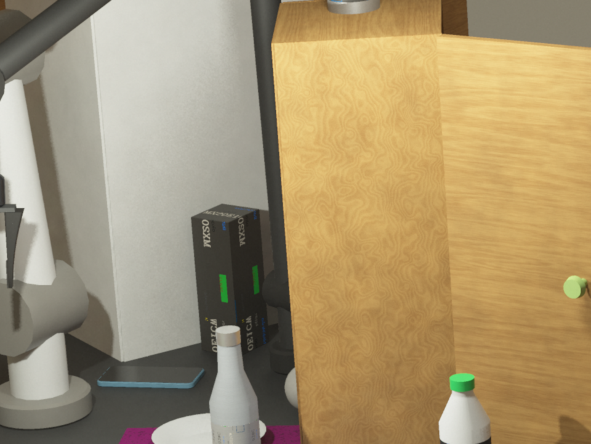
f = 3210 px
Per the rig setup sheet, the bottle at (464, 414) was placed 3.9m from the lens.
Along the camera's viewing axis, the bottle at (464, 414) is 3.9m out.
